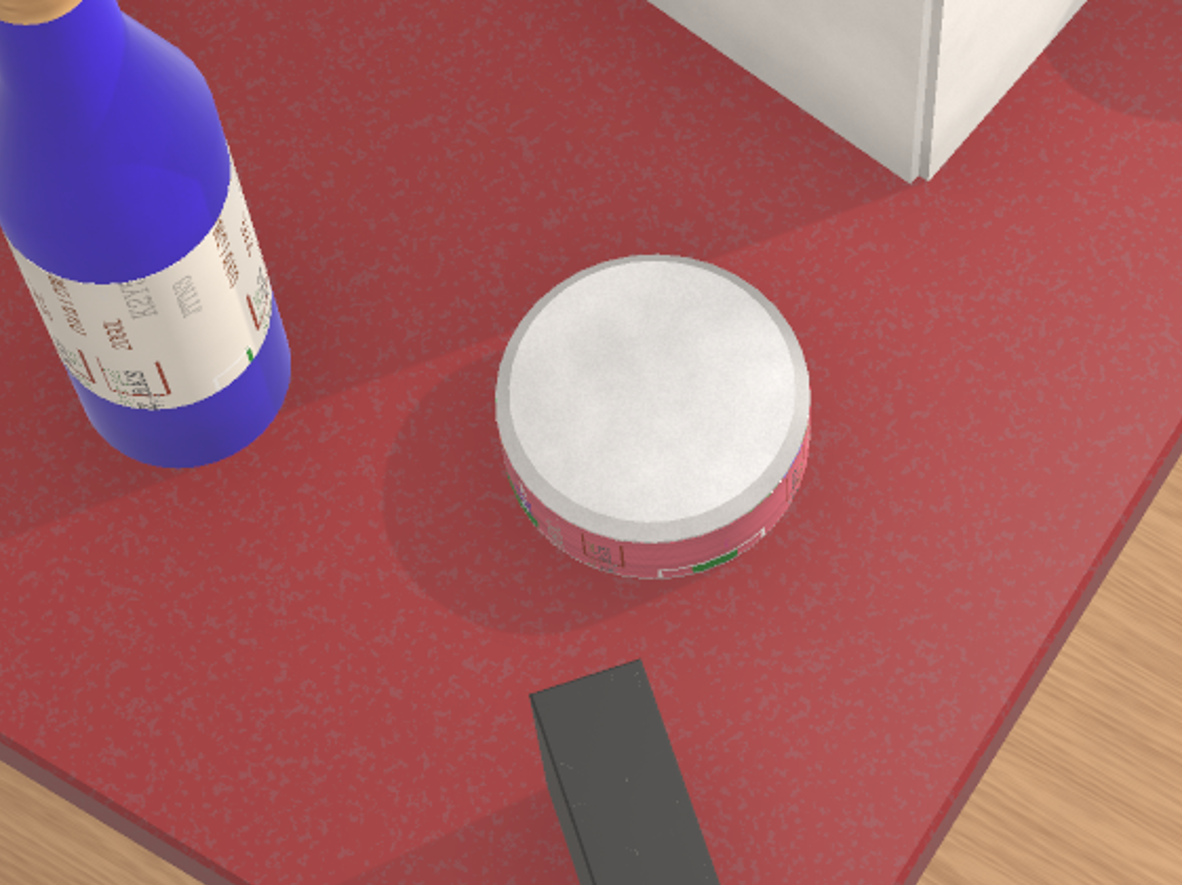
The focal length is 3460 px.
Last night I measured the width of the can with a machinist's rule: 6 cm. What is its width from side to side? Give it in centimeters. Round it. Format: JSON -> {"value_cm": 6}
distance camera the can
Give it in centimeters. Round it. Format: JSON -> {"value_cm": 67}
